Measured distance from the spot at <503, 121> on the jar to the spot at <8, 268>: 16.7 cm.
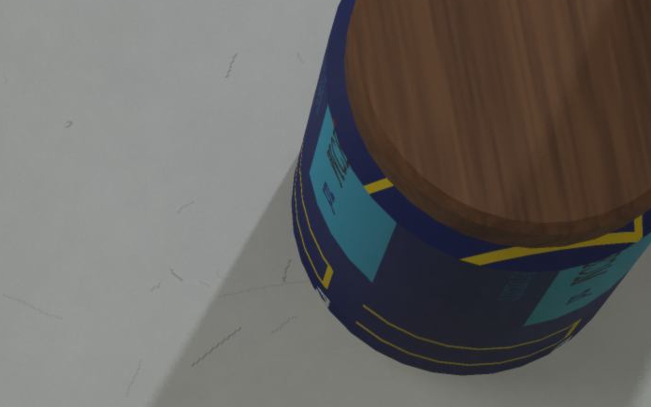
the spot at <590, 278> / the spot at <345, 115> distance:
6.4 cm
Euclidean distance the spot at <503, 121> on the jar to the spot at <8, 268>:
16.7 cm
